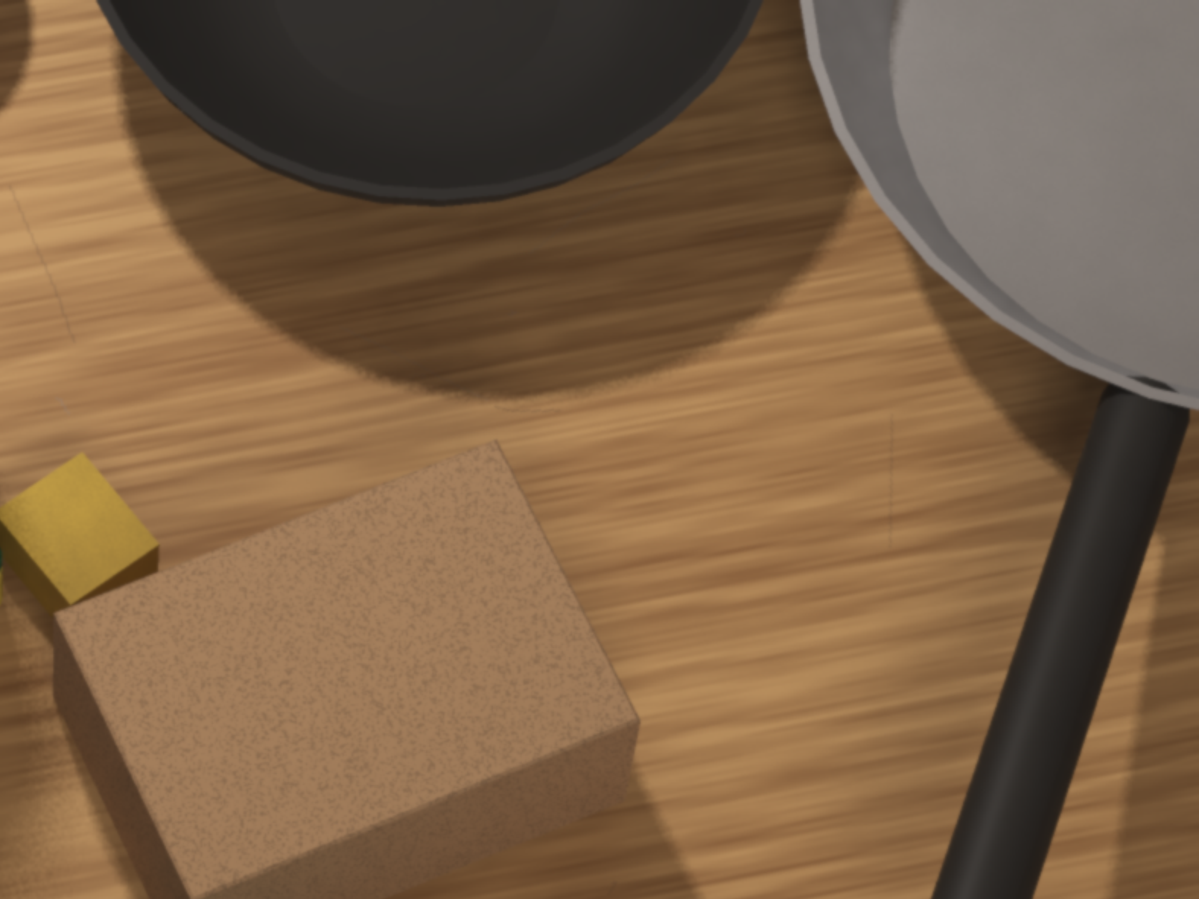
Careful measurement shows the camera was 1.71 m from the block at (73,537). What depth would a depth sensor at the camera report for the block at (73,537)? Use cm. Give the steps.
Distance = 171.0 cm (your figure)
No estimate is needed, so the answer is 171.0 cm.
